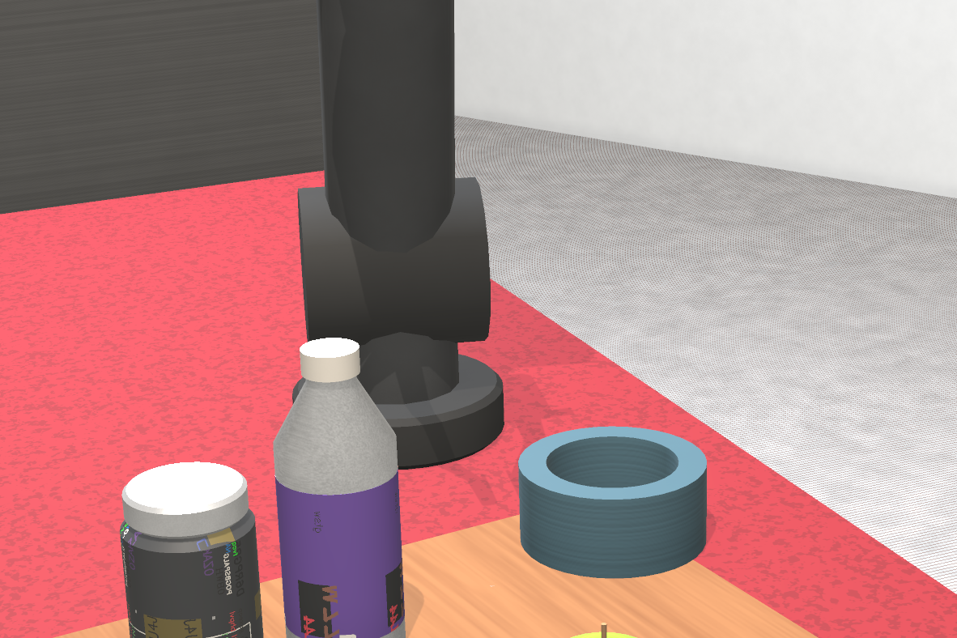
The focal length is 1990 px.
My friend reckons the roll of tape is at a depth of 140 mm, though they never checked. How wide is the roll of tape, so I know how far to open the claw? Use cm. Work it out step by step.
Depth ≈ 112.8 cm
Opposite edges: (519, 502), (706, 502)
Size in pixels = 706 − 519 = 187 px
Real size = depth × size in pixels / focal length = 112.8 × 187 / 1990 = 10.6 cm
